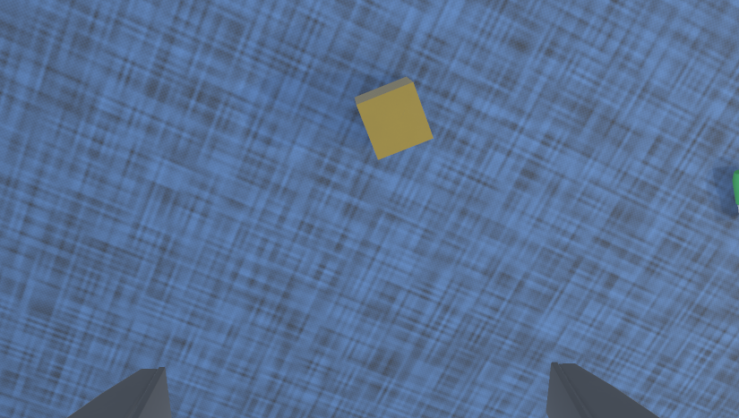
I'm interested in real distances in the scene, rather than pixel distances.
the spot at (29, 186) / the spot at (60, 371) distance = 14.6 centimeters
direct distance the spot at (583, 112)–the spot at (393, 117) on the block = 14.2 centimeters
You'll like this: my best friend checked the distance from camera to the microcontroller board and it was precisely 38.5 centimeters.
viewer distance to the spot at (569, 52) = 41.1 centimeters
